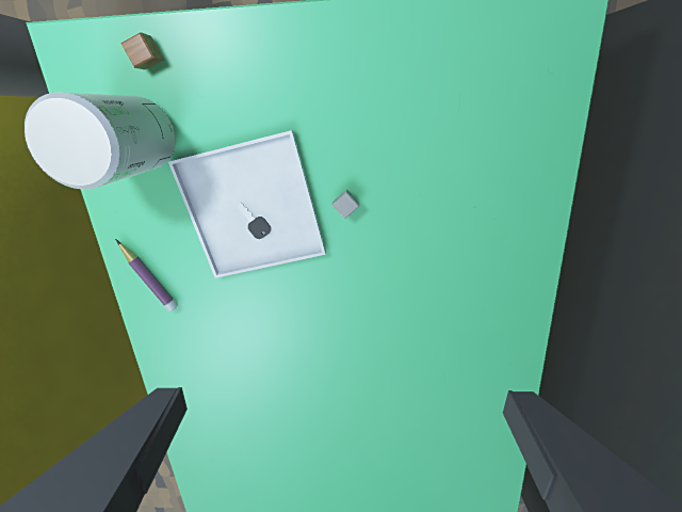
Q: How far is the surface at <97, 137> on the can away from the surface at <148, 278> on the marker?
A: Close to 0.2 meters.
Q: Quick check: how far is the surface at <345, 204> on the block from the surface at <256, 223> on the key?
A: Approximately 0.106 meters.
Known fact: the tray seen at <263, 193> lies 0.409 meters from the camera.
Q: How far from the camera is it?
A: Using the given value, 0.409 meters.
